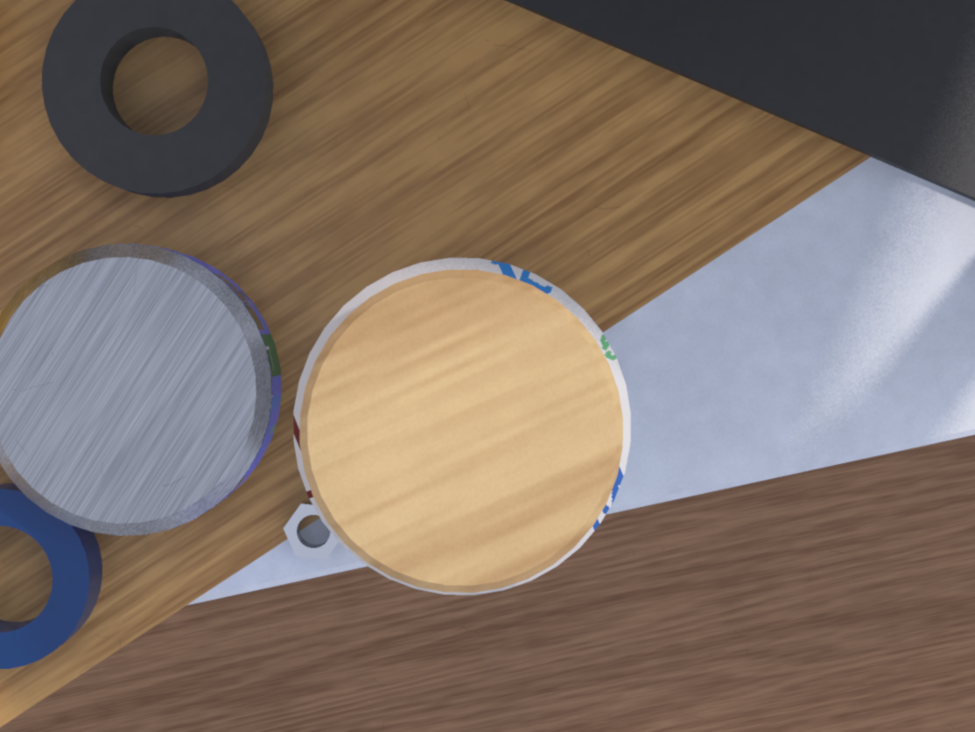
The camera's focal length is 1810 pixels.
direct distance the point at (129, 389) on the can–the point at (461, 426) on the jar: 0.14m
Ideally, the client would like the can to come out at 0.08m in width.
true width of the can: 0.09m
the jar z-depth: 0.42m
